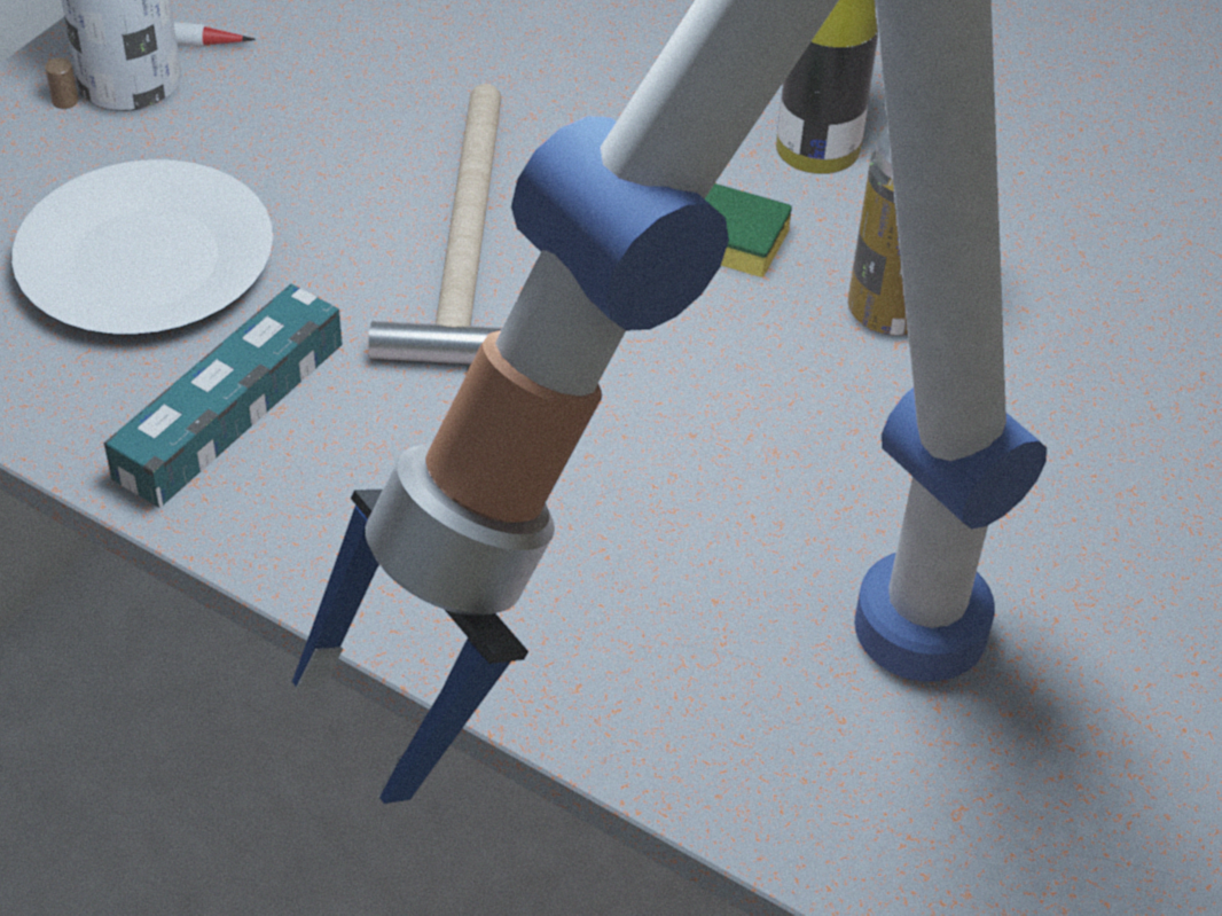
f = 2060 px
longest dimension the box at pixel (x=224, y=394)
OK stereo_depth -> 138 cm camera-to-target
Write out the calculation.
Depth ≈ 138.0 cm (your figure)
Opposite edges: (121, 484), (326, 302)
Span in the image = sqrt((326 - 121)^2 + (484 - 302)^2) = 274 px
Actual span = depth * span in the image / focal length = 138.0 * 274 / 2060 = 18.4 cm
